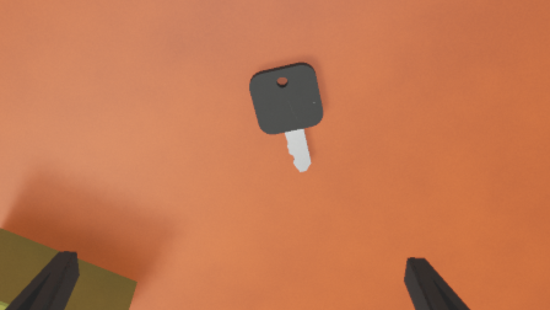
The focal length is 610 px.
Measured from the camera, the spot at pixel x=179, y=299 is 11 inches away.
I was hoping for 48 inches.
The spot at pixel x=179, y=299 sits 11 inches from the camera.
